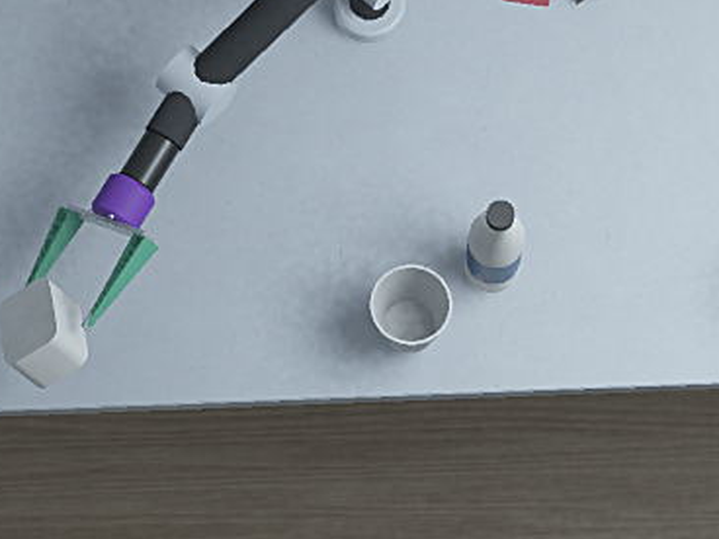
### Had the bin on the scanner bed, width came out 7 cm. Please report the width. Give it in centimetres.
7 cm.

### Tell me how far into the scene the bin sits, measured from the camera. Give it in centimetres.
268 cm.

